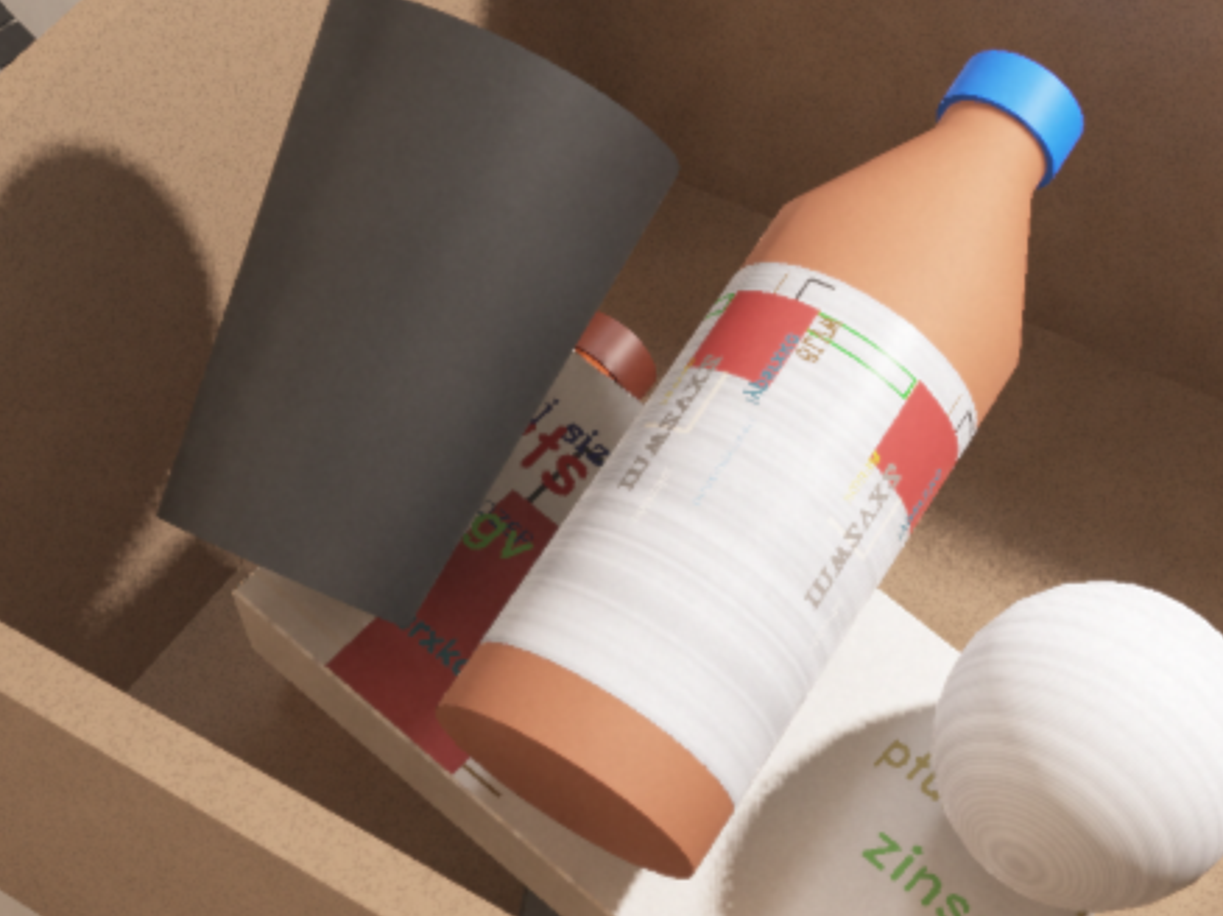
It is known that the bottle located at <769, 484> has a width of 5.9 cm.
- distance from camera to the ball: 41.5 cm.
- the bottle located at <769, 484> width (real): 5.9 cm.
